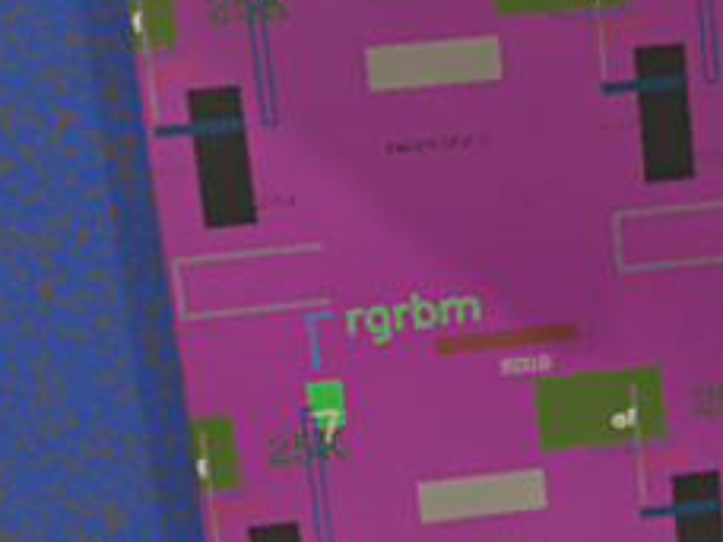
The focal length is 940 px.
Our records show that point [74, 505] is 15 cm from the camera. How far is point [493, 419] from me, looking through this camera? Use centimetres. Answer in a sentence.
Point [493, 419] sits 13.4 cm from the camera.
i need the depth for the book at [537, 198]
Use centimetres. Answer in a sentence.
Along the camera's viewing axis, the book at [537, 198] is 13.1 cm out.
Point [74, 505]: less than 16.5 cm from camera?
Yes.
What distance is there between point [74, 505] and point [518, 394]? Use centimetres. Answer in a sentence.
Taking depth into account, point [74, 505] and point [518, 394] are 6.9 cm apart.
